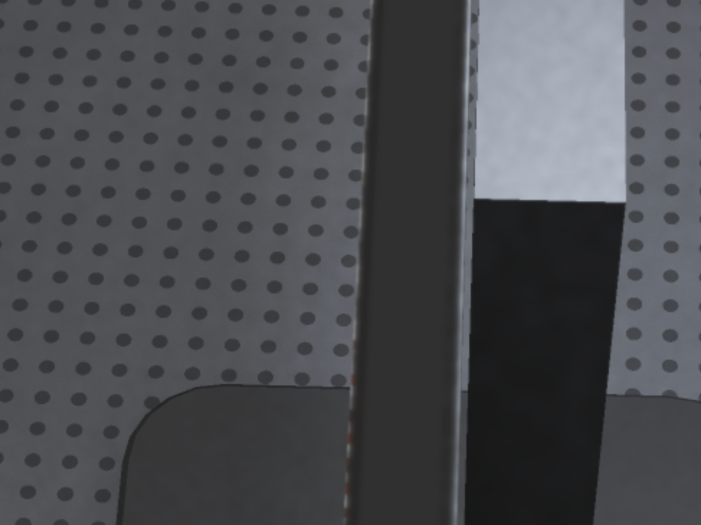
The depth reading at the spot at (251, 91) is 85.8cm.
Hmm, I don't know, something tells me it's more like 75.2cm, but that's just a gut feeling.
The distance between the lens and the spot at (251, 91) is 85.8cm.
